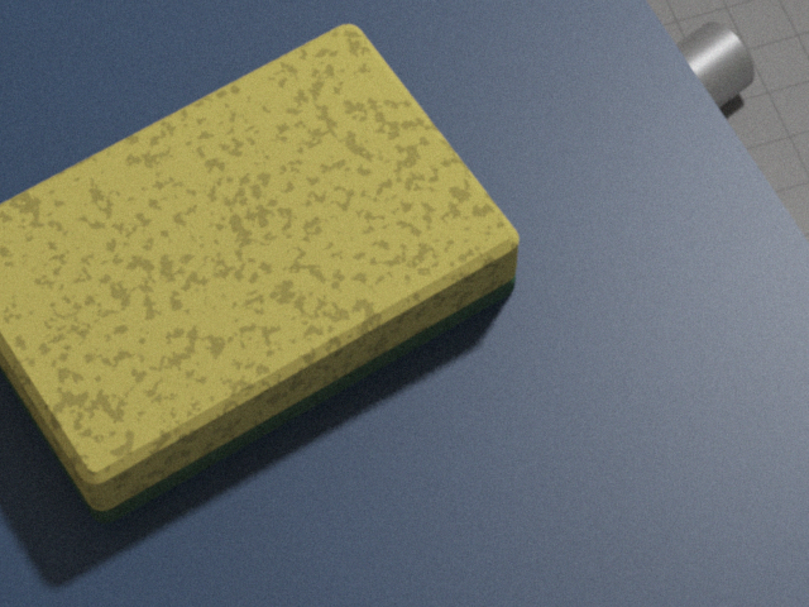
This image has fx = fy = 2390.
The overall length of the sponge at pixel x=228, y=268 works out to 11.5 cm.
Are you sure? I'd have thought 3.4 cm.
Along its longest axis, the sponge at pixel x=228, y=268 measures 11.5 cm.
